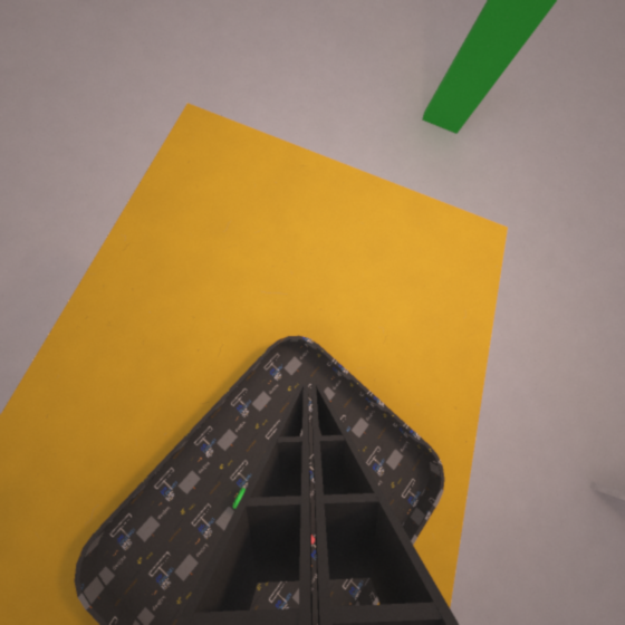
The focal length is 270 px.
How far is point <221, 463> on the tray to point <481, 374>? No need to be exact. 33 centimeters
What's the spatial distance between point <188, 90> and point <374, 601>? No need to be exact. 204 centimeters
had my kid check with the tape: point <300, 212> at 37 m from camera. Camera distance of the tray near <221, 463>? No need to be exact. 29 centimeters
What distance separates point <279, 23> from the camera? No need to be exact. 167 centimeters
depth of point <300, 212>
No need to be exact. It looks closer to 37 centimeters, so I'd double-check that 37 m.
